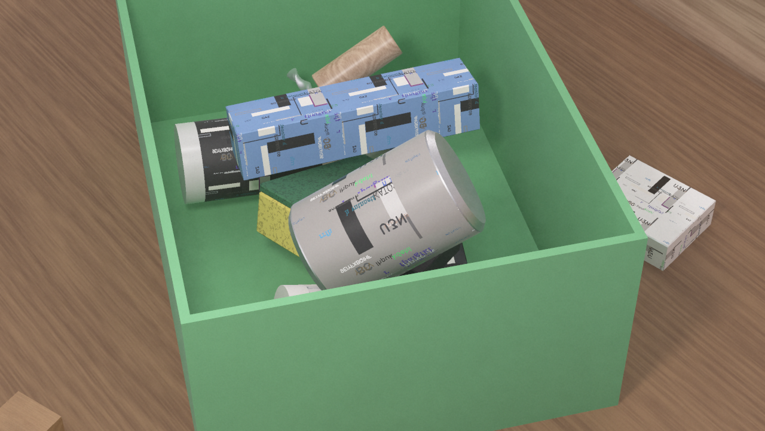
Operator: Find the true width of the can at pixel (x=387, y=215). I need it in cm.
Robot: 7.3 cm
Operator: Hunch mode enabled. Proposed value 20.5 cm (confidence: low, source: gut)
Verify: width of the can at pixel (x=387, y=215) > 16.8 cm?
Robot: nope
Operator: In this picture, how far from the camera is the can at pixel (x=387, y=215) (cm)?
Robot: 88.3 cm
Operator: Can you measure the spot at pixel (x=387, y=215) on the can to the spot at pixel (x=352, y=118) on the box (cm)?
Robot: 18.3 cm
